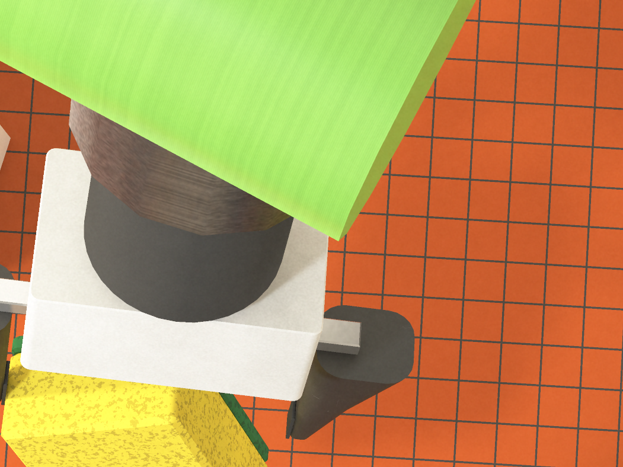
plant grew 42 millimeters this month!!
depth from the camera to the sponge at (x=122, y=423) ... 904 millimeters
